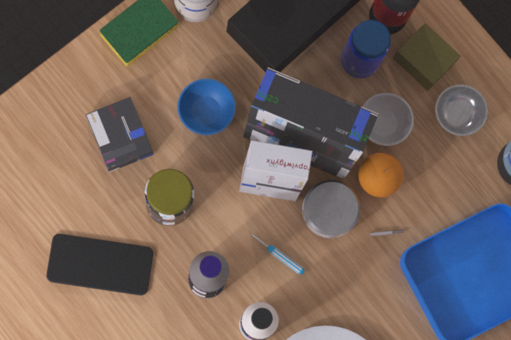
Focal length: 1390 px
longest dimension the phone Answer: 0.15 metres.
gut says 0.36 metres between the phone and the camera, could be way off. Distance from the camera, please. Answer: 2.08 metres.
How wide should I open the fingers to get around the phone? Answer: 0.07 metres.
